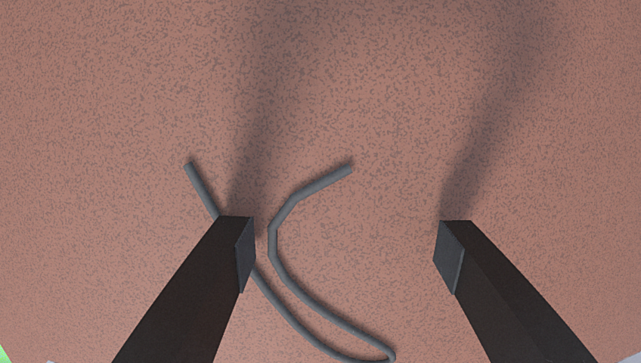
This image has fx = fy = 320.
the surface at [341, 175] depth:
12.6 cm
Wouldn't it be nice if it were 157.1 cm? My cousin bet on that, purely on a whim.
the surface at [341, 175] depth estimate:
12.6 cm
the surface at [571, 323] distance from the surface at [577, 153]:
13.3 cm
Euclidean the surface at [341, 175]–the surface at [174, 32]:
9 cm
